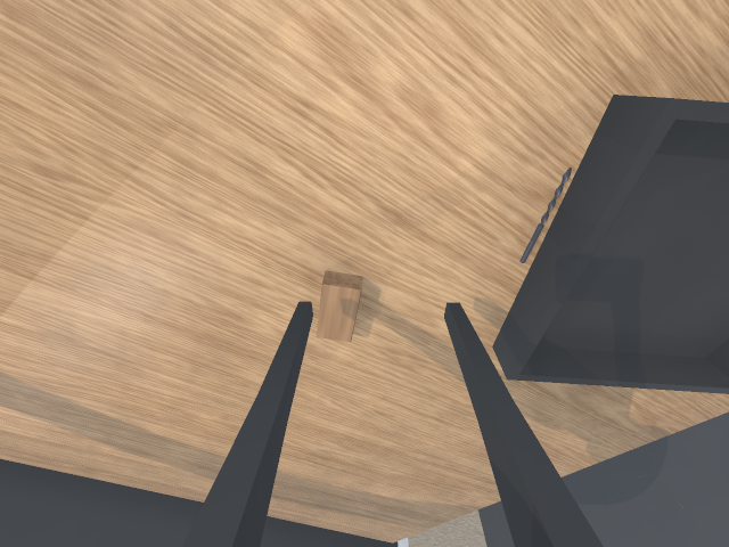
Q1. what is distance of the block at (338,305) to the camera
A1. roughly 18.8 cm

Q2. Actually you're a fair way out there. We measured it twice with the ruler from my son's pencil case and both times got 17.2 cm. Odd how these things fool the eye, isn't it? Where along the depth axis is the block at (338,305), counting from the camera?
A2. 17.2 cm

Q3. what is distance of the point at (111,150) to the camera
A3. roughly 13.9 cm

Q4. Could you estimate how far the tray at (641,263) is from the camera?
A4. roughly 16.4 cm

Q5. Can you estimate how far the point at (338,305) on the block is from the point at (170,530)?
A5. roughly 46.3 cm

